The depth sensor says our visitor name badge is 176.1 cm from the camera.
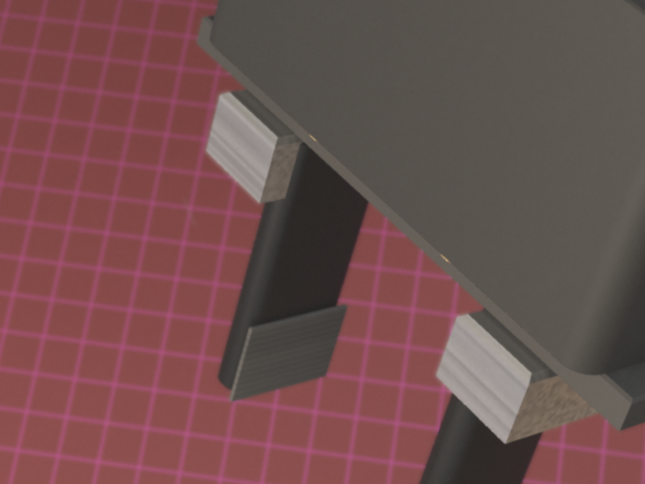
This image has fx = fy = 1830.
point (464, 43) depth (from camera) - 26 cm
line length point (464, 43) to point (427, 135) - 1.6 cm
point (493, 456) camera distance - 29.2 cm
